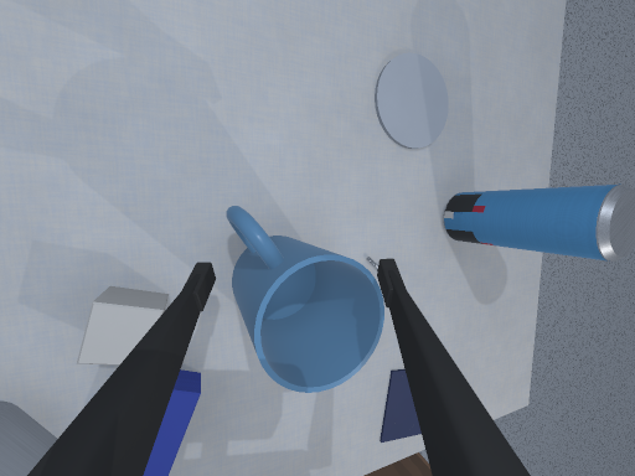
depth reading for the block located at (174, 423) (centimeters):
19.1
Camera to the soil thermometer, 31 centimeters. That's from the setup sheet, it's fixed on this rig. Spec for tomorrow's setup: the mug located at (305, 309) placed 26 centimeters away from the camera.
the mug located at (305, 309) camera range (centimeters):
23.9
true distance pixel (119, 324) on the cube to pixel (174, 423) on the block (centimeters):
8.2
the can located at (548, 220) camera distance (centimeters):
20.8
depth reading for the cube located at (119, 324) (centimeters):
16.5
